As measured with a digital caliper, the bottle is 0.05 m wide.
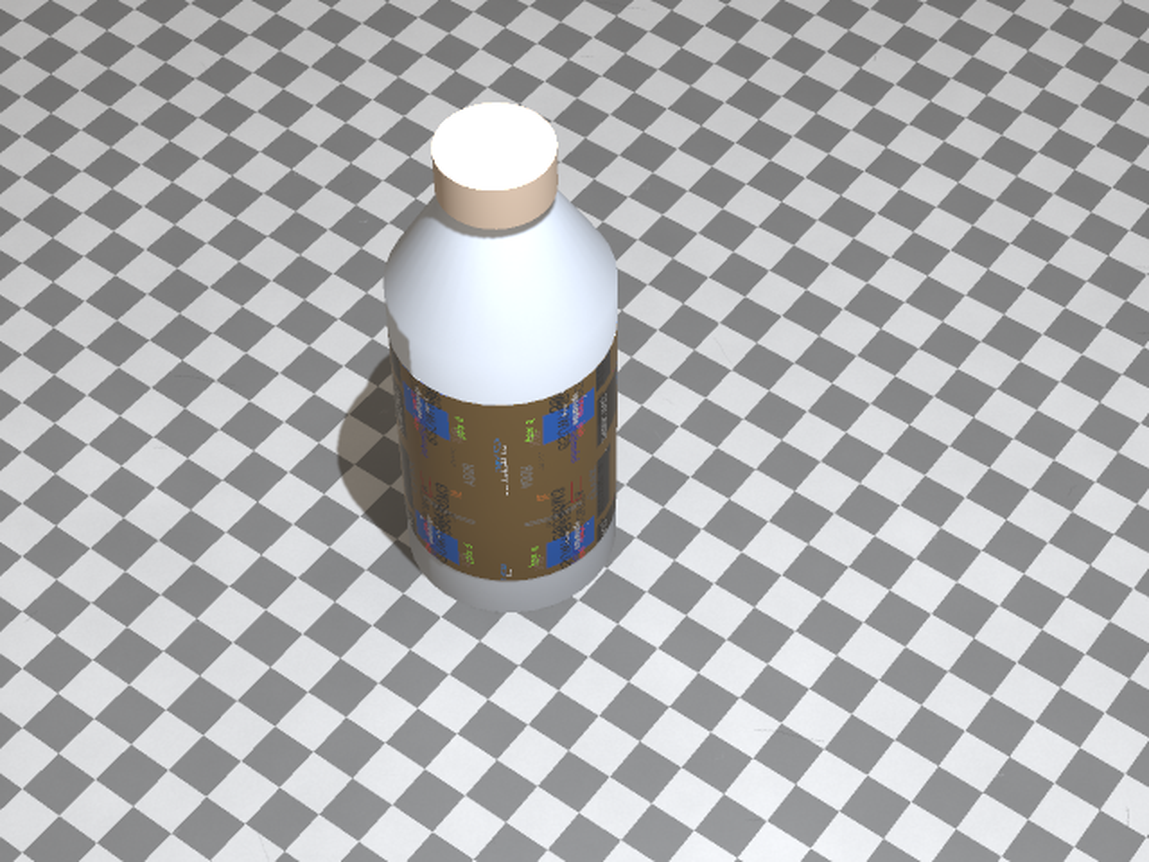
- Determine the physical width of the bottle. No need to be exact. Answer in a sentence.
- The bottle has a width of 0.05 m.
